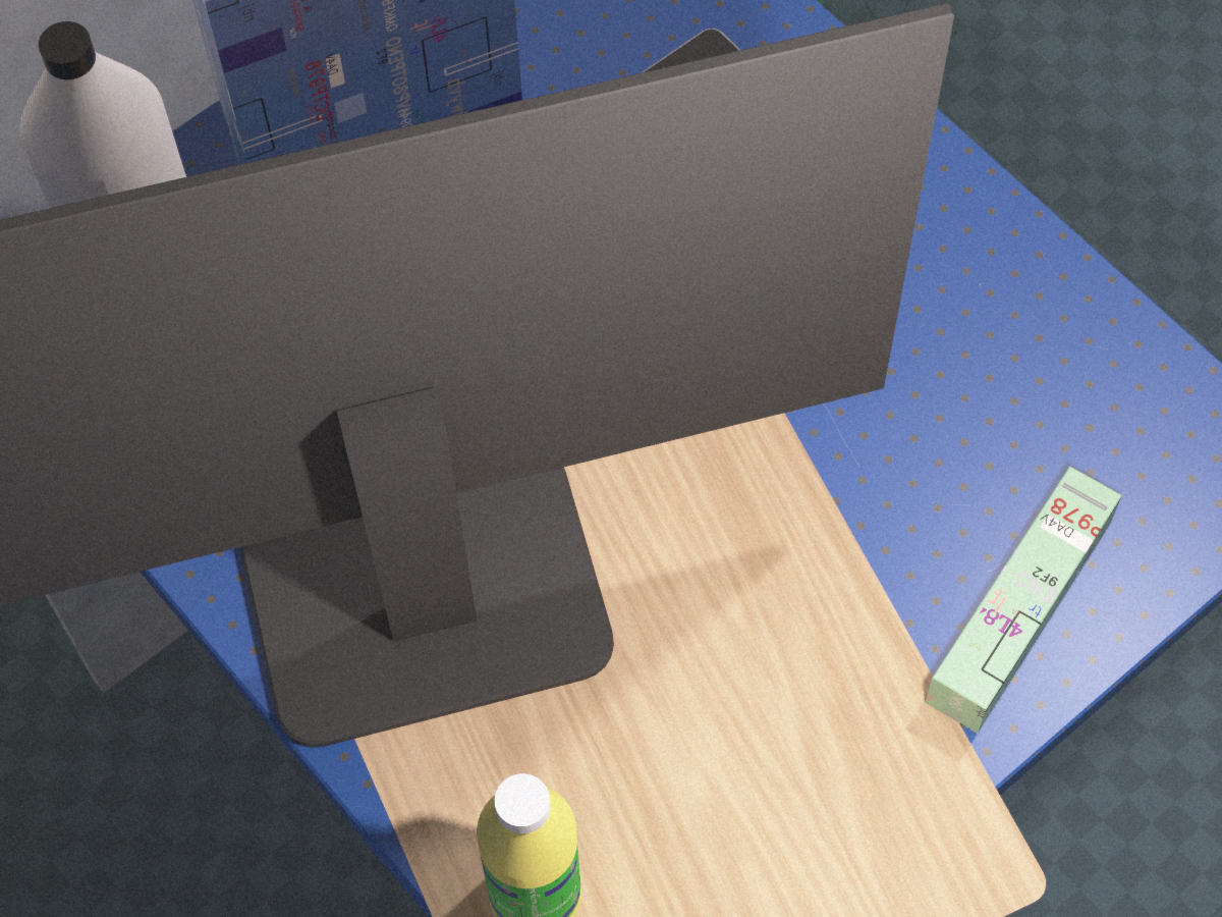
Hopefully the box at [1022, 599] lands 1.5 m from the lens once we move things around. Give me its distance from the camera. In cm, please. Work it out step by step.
True size ≈ 18.2 cm
Edge pixels: (948, 715), (1097, 481)
Size in the image = √((1097 - 948)² + (715 - 481)²) = 277 px
Focal length ≈ 2370 px
Distance = focal length × true size / size in the image = 2370 × 18.2 / 277 = 155.7 cm
